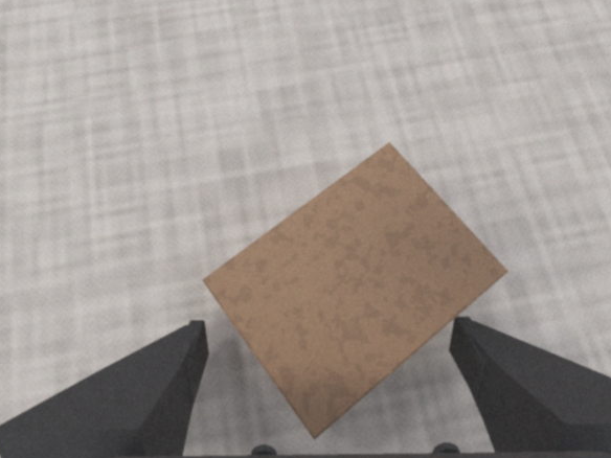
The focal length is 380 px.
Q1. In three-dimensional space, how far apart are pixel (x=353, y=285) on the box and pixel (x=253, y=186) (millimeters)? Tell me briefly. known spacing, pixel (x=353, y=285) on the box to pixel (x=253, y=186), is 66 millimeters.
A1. 66 millimeters

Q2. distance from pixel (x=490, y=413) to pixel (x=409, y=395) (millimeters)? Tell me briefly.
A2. Straight line: 34 millimeters.

